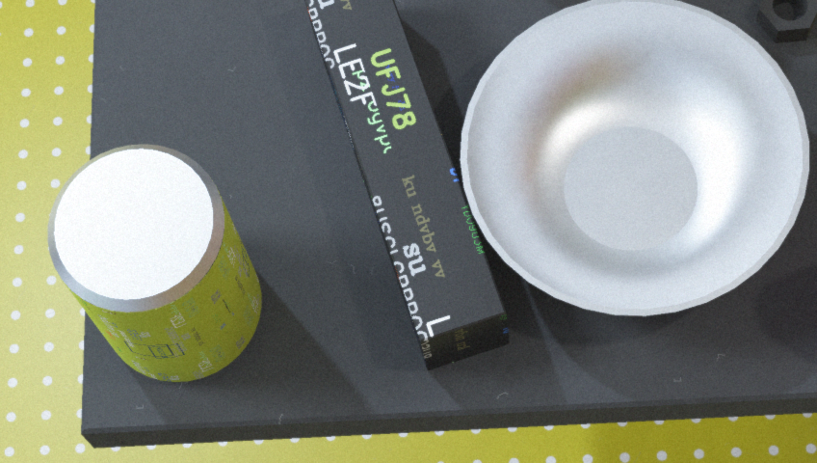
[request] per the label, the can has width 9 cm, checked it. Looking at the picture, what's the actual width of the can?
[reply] 9 cm
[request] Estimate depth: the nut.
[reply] 111.9 cm
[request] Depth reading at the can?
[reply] 96.9 cm
